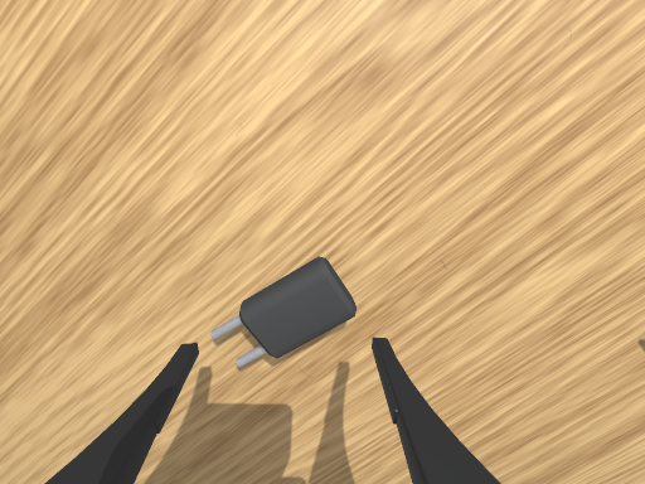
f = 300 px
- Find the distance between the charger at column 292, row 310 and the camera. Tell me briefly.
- It's roughly 12.7 cm from the lens.
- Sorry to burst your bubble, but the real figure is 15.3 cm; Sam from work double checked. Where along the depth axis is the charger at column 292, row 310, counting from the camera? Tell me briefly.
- Based on your figure, 15.3 cm.
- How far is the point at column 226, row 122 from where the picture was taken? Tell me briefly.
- It's 14.1 cm away.
